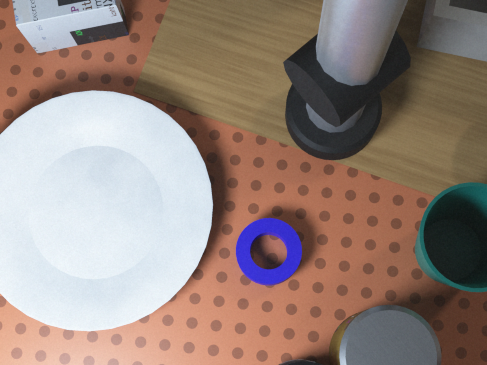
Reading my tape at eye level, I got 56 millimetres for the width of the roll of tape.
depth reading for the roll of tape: 728 millimetres
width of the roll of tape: 56 millimetres
